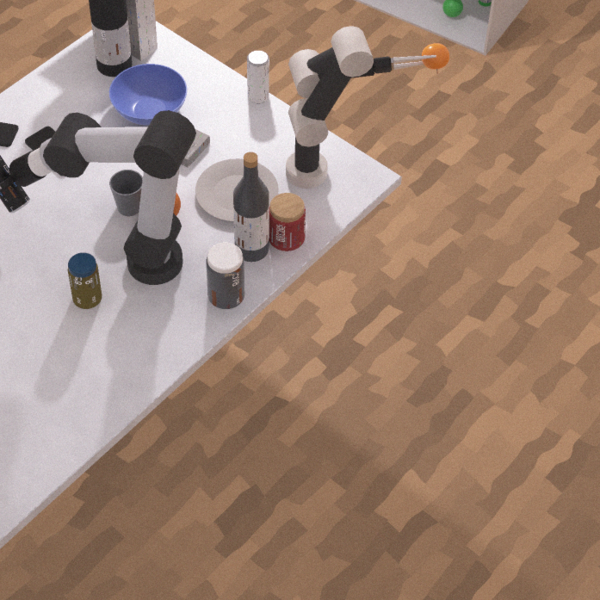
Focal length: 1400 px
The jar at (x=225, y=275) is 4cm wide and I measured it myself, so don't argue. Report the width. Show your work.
True span = 4.0 cm (given)
There's nothing to calculate: the width is 4.0 cm.
